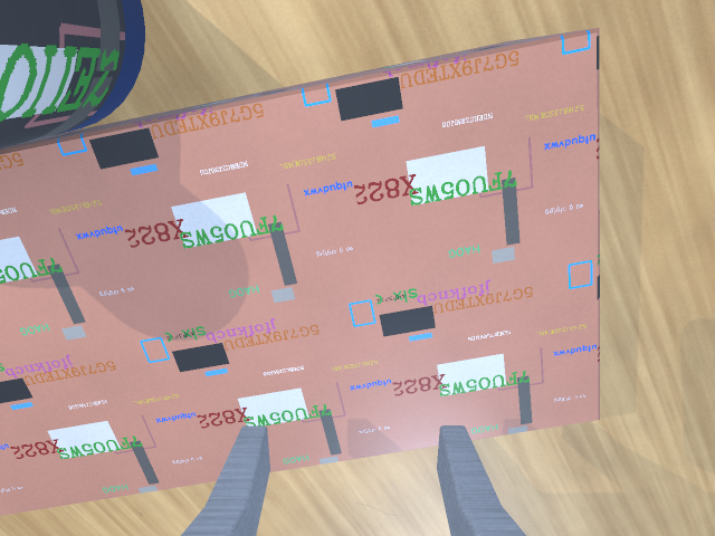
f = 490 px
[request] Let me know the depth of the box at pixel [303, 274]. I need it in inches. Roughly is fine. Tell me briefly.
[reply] Somewhere near 5 inches.
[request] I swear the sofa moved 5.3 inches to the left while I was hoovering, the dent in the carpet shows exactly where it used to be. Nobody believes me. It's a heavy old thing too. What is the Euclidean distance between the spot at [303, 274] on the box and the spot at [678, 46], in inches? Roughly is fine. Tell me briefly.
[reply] roughly 6 inches
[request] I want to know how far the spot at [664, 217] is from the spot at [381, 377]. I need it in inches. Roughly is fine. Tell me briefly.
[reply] Somewhere around 5 inches.
